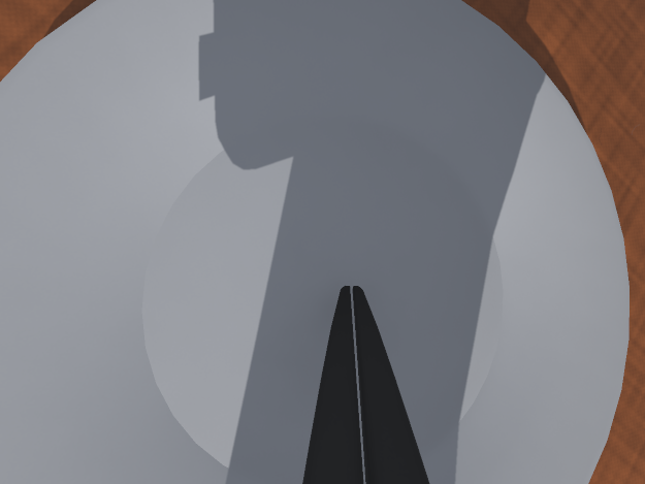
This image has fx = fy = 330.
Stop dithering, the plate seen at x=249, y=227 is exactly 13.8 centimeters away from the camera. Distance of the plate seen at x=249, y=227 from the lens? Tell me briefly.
Depth: 13.8 centimeters.

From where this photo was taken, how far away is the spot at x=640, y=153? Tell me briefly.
19.9 centimeters from the camera.

